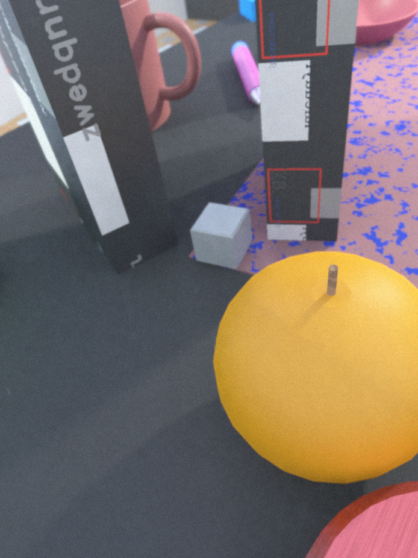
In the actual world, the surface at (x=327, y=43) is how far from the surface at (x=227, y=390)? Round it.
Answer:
about 14cm
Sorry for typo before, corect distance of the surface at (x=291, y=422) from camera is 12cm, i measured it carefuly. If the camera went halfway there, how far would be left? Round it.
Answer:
6cm
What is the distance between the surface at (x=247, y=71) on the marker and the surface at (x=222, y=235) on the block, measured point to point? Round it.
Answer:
about 22cm
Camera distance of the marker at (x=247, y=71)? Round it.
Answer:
about 37cm
